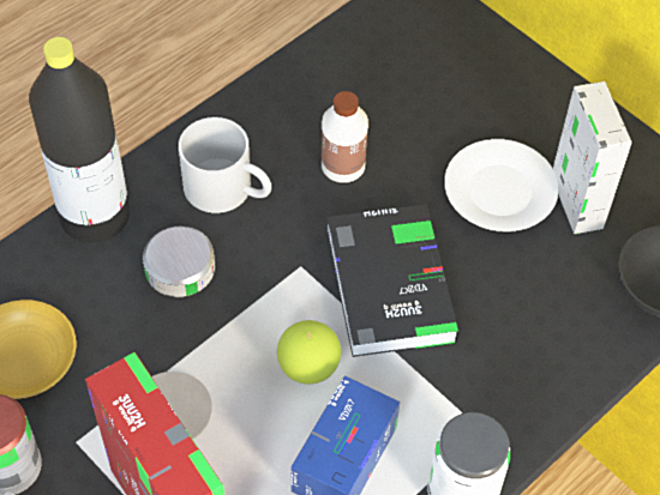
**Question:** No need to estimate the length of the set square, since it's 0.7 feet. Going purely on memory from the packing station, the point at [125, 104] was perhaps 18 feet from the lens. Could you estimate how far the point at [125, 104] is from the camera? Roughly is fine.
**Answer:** 10 feet

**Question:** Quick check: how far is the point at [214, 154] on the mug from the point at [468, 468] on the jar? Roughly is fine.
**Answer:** 2 feet

